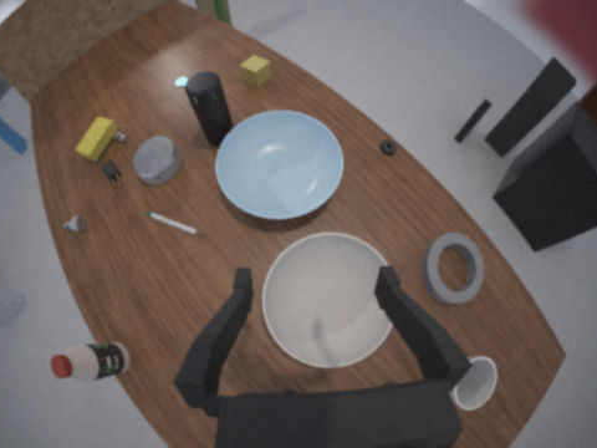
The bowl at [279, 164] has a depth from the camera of 42.9 cm.
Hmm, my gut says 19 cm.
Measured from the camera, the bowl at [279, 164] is 42.9 cm away.
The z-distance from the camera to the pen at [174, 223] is 39 cm.
